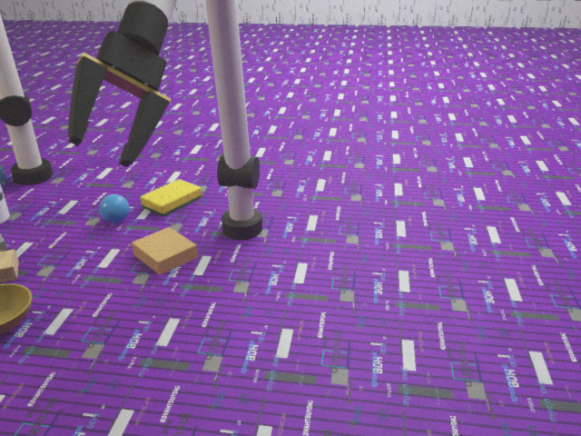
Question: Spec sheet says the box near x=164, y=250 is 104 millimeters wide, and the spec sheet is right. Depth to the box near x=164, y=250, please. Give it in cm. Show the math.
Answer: Actual span ≈ 10.4 cm (from the question)
Edge pixels: (141, 260), (189, 240)
Span in the image = √((189 − 141)² + (260 − 240)²) = 52 px
Focal length ≈ 530 px
Depth = focal length × actual span / span in the image = 530 × 10.4 / 52 = 106.0 cm
